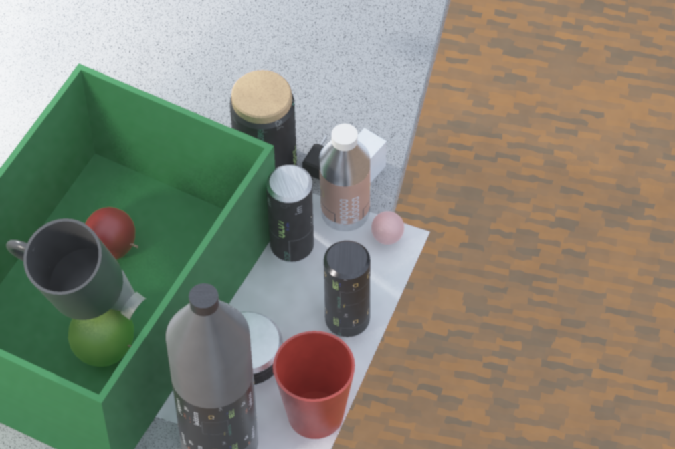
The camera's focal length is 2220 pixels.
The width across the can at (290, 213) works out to 0.05 m.
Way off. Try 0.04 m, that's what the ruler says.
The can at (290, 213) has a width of 0.04 m.
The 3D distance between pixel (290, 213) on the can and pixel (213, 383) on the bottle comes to 0.24 m.
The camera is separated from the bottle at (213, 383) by 1.82 m.
